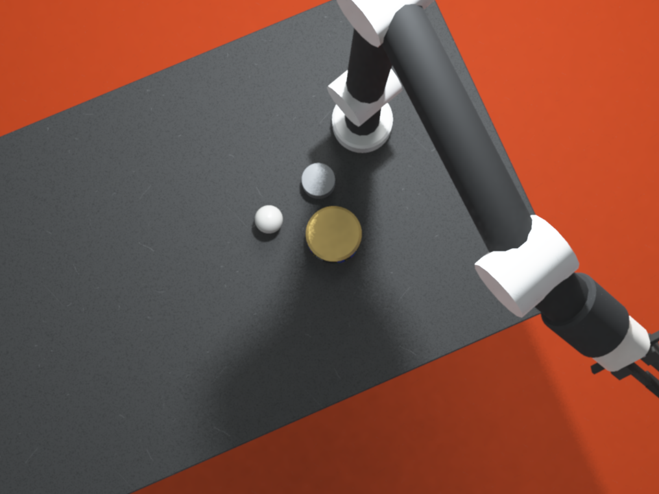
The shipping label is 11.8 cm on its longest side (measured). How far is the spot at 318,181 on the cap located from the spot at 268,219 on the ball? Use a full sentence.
A string stretched from the spot at 318,181 on the cap to the spot at 268,219 on the ball would measure 9.8 cm.
